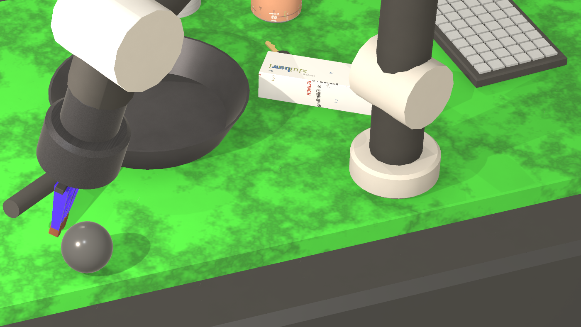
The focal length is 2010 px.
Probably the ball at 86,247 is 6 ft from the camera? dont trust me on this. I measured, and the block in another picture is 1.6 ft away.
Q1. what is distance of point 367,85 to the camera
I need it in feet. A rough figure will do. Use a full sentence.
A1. The camera sees point 367,85 at a depth of 7 ft.

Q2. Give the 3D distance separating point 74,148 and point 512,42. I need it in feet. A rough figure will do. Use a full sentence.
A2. The direct distance between point 74,148 and point 512,42 works out to 3 ft.

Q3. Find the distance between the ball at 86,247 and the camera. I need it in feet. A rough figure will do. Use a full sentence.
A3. The camera is separated from the ball at 86,247 by 7 ft.

